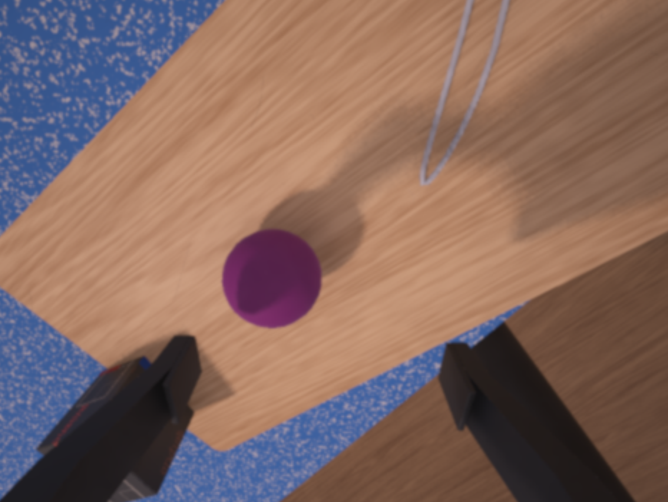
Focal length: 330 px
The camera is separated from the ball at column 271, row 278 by 16.3cm.
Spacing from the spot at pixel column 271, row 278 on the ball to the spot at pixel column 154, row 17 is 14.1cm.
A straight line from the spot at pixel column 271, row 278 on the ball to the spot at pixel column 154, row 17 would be 14.1cm long.
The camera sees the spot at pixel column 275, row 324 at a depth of 17.6cm.
